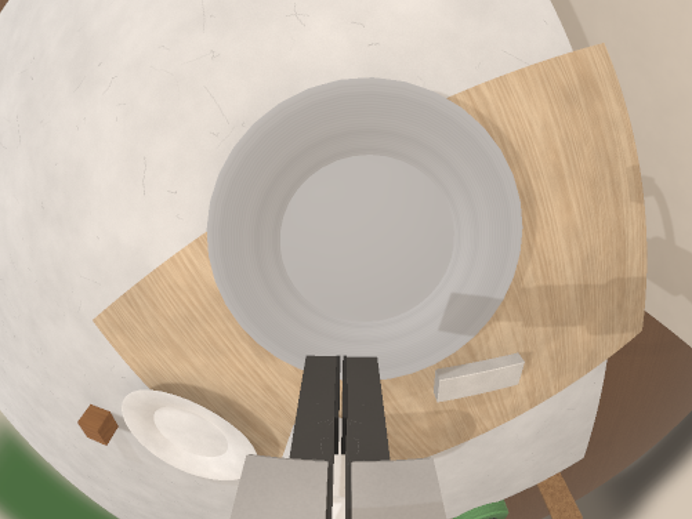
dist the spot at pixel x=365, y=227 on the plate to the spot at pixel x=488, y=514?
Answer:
18.2 inches.
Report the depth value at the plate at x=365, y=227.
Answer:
6.5 inches.
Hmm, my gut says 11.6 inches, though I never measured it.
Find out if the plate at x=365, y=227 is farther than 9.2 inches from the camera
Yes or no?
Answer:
No.
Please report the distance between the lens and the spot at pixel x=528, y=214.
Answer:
6.6 inches.
